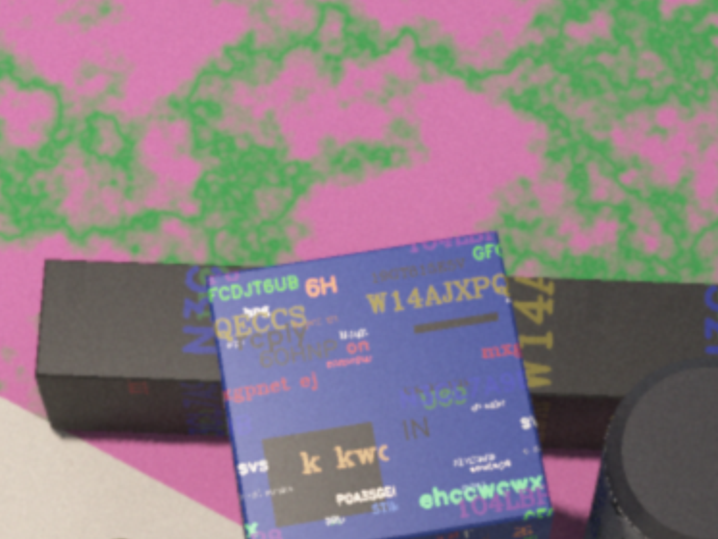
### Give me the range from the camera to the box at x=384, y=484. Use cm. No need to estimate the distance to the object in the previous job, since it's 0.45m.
The box at x=384, y=484 sits about 69 cm away.

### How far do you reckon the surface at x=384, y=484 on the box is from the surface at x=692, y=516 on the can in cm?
About 10 cm.

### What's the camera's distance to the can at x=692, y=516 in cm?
Roughly 75.2 cm.

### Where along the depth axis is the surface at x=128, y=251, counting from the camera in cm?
92.3 cm, roughly.

